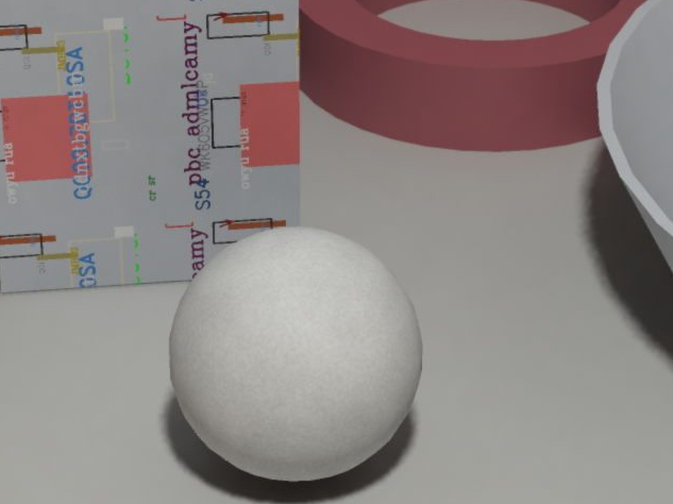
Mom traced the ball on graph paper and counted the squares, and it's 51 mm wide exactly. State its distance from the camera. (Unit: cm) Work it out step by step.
True size = 5.1 cm (as stated)
Endpoints: (169, 354), (421, 354)
Size in pixels = 421 - 169 = 252 px
Focal length ≈ 2480 px
Distance from the camera = focal length * true size / size in pixels = 2480 * 5.1 / 252 = 50.2 cm
